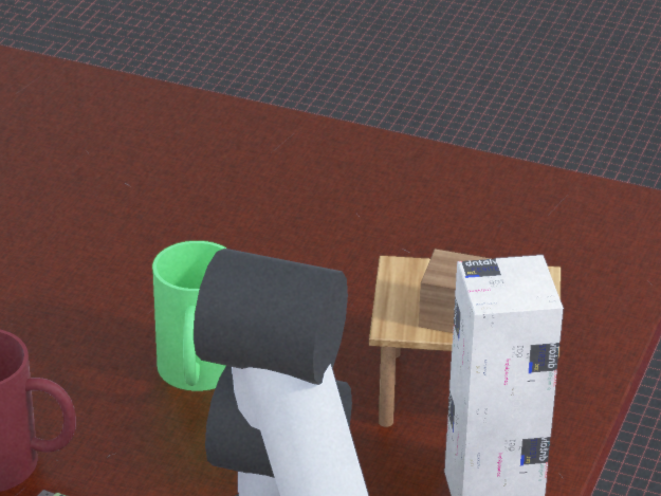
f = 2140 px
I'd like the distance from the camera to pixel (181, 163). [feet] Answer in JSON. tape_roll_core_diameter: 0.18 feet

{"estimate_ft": 6.7}

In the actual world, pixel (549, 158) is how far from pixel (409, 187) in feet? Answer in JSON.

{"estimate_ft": 4.7}

